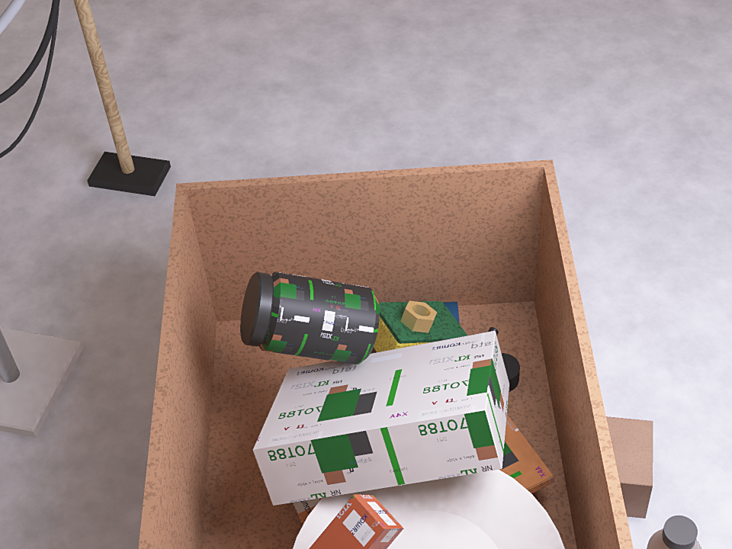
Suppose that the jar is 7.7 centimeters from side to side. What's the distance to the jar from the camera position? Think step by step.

Physical size = 7.7 cm, as given
Edge pixels: (303, 356), (316, 278)
Size in the image = sqrt((316 - 303)**2 + (356 - 278)**2) = 79 px
Focal length ~ 1190 px
Depth = focal length * physical size / size in the image = 1190 * 7.7 / 79 = 116.0 cm
